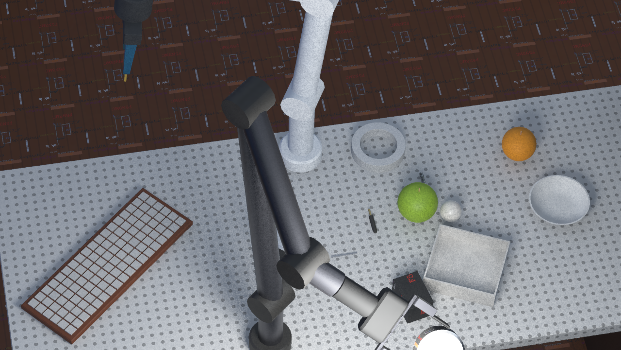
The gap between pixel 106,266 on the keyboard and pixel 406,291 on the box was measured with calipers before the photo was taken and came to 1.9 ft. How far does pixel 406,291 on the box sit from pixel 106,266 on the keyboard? 1.9 ft
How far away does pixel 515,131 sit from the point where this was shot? 14.1 ft
